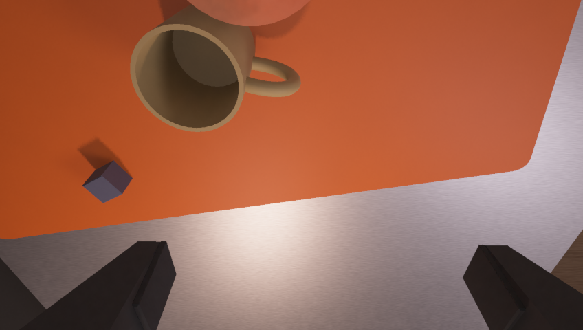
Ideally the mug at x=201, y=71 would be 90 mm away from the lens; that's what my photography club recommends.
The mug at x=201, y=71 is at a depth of 258 mm.
